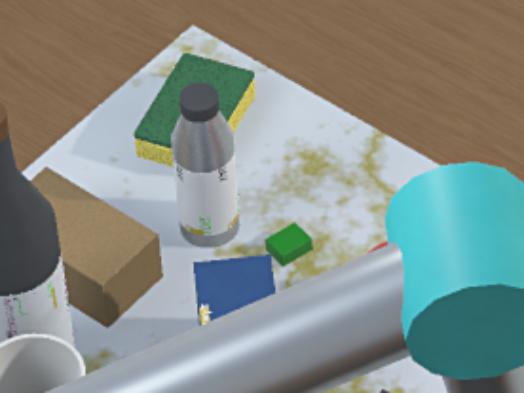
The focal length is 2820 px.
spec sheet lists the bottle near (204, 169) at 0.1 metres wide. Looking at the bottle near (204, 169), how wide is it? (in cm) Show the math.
True size ≈ 10.0 cm, as given
No estimate is needed, so the answer is 10.0 cm.
